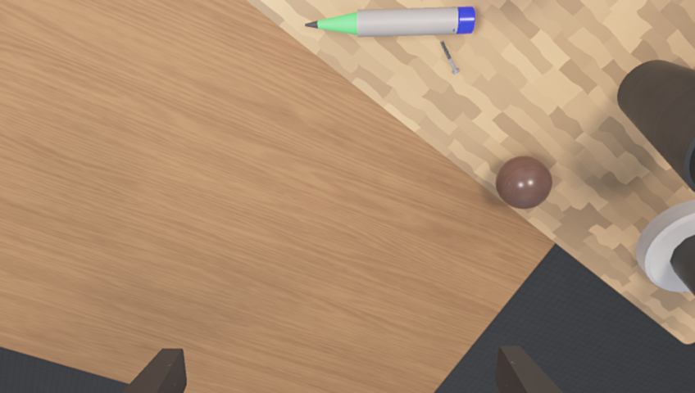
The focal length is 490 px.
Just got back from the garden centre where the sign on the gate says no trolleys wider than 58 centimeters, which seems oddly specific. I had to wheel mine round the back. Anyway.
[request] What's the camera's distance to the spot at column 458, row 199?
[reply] The spot at column 458, row 199 sits about 43.1 centimeters away.
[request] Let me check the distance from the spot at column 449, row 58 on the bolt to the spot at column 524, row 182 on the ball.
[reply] Approximately 10.9 centimeters.
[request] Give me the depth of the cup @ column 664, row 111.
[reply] Roughly 31 centimeters from the viewpoint.
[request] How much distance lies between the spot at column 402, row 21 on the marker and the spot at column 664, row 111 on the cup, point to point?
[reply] They're about 17.7 centimeters apart.
